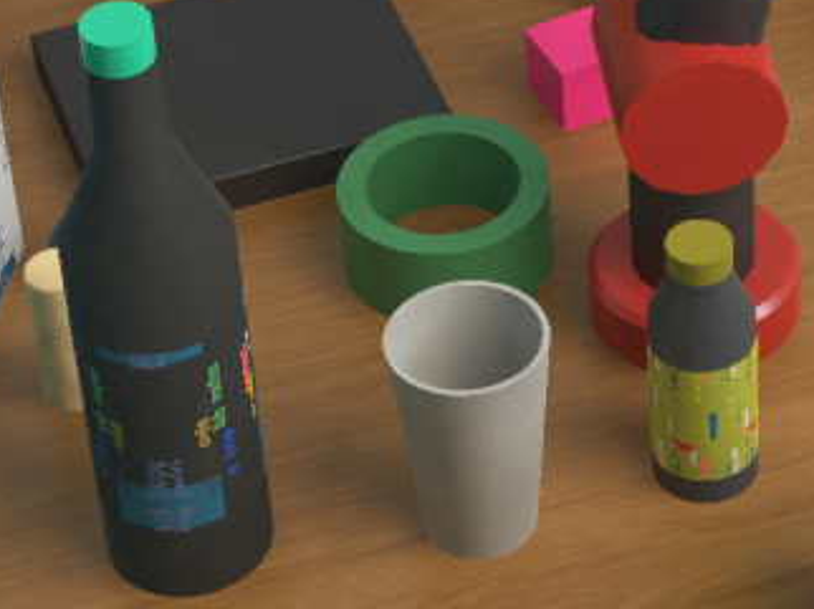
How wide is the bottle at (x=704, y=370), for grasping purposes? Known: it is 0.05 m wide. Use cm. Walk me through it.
True size = 5.0 cm (from the question)
No estimate is needed, so the answer is 5.0 cm.
